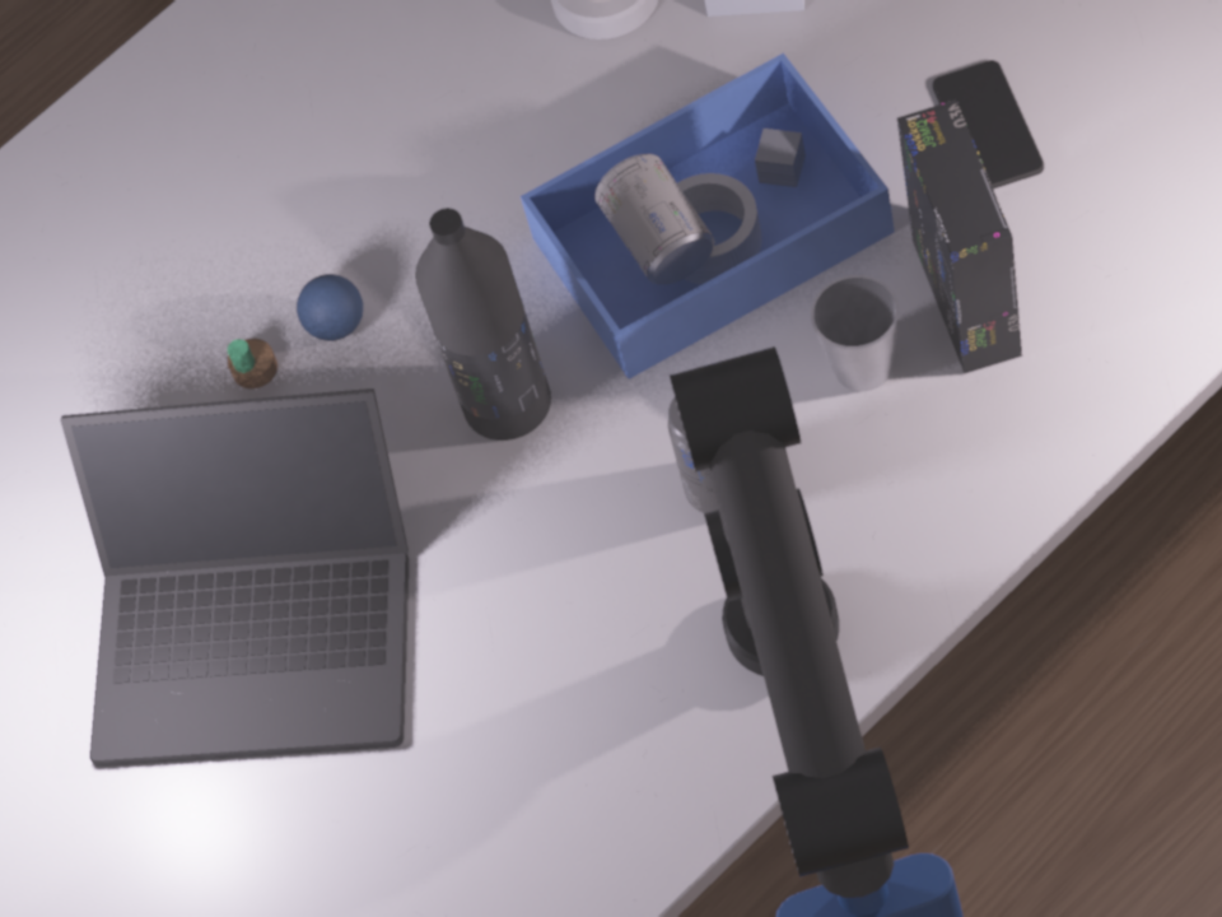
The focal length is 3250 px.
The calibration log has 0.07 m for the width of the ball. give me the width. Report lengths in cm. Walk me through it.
Actual size ≈ 7.0 cm, as given
Answer: 7.0 cm
